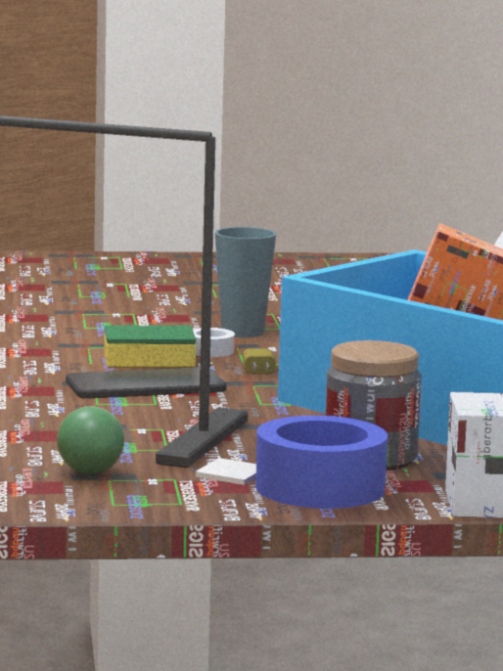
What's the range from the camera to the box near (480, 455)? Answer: 6 feet
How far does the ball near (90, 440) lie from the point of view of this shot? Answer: 6 feet
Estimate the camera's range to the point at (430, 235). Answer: 18 feet
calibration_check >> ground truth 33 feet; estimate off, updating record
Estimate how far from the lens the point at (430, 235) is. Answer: 33 feet
